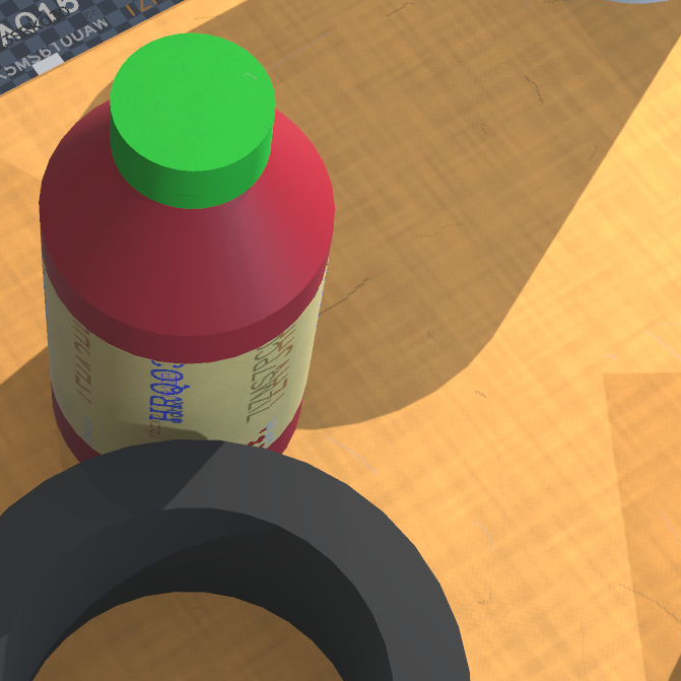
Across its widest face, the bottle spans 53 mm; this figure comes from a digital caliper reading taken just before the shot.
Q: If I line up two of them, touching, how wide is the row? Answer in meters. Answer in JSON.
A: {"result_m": 0.106}
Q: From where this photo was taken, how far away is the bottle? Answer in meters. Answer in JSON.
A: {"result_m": 0.361}
